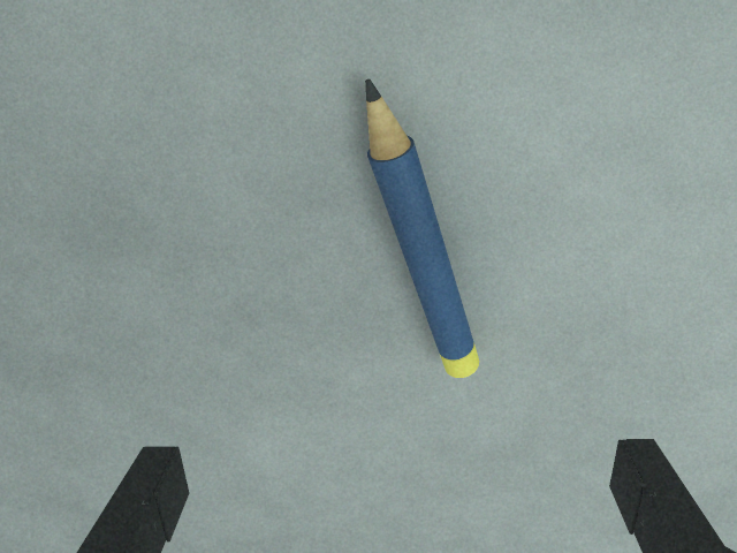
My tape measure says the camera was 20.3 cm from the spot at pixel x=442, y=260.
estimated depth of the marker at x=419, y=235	19.3 cm
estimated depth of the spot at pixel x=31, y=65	18.1 cm
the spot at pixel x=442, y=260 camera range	20.3 cm
